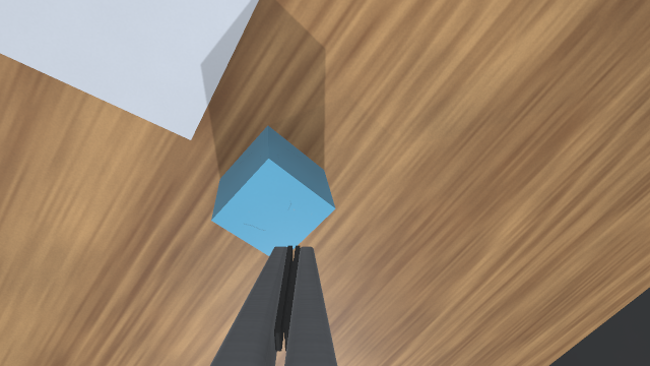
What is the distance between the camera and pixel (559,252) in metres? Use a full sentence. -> Relative to the camera, pixel (559,252) sits at a depth of 0.203 meters.
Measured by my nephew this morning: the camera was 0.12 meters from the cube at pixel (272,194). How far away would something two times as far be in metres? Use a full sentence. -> That would be 0.24 meters.
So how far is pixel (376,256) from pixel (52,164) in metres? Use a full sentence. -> The 3D distance between pixel (376,256) and pixel (52,164) comes to 0.129 meters.
